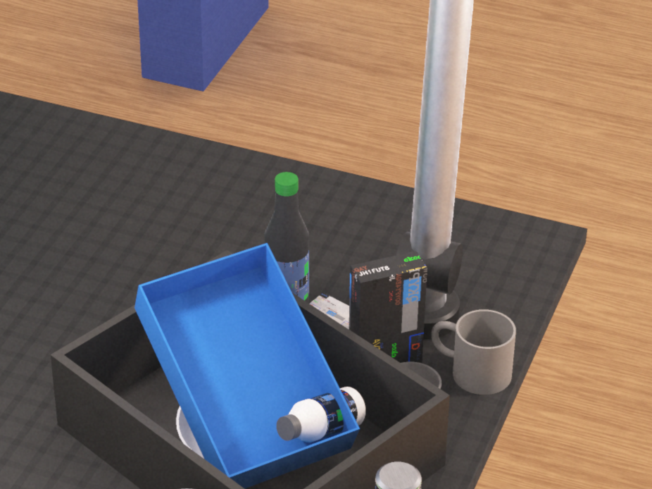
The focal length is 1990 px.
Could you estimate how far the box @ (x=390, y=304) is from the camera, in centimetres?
257 centimetres
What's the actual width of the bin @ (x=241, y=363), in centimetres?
19 centimetres
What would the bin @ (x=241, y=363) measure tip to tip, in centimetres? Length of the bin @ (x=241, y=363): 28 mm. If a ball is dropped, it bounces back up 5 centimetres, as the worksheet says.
Roughly 28 centimetres. The 28 mm figure must have the wrong number or unit.
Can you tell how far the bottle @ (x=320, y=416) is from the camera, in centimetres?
240 centimetres
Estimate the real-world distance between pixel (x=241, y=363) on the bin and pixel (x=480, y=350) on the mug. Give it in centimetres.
32 centimetres
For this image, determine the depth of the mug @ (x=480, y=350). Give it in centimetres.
256 centimetres
